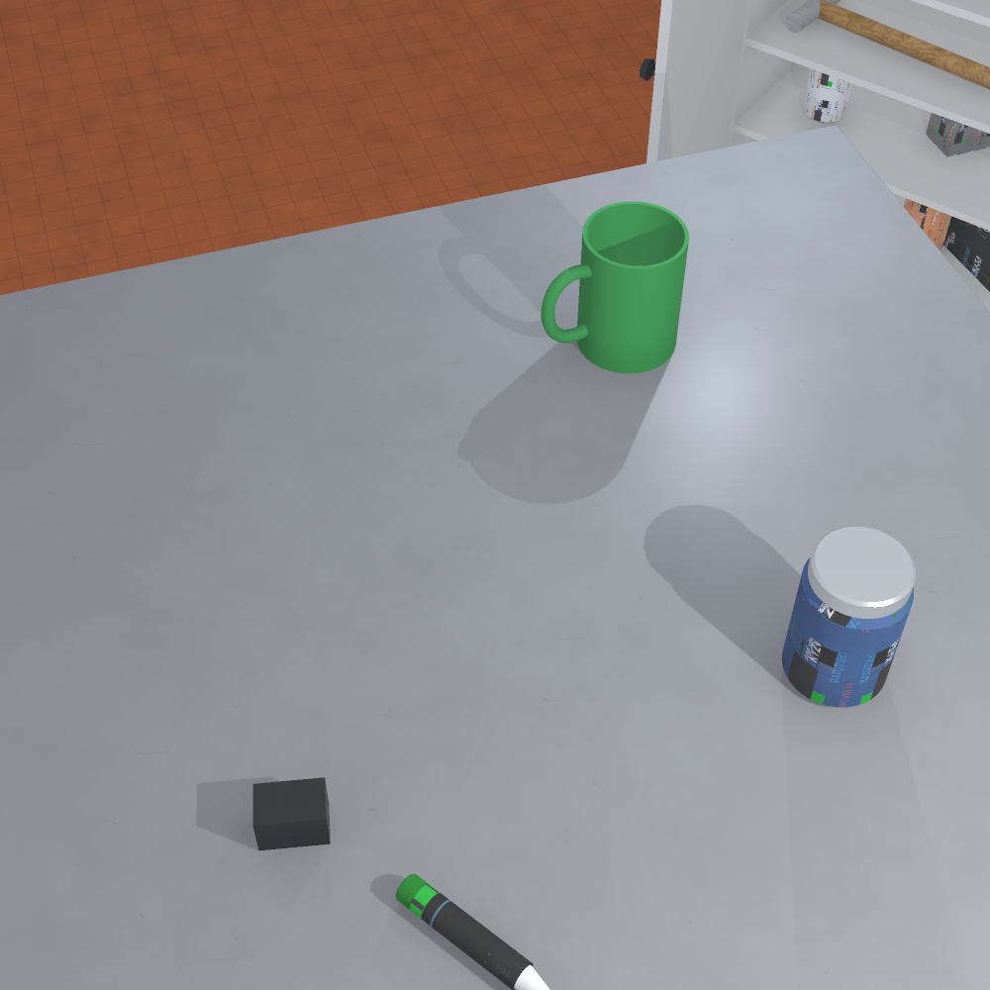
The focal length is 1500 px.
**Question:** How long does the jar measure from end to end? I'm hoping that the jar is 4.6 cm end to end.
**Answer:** About 11.5 cm.

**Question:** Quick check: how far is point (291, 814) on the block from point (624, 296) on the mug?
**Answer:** About 44.2 cm.

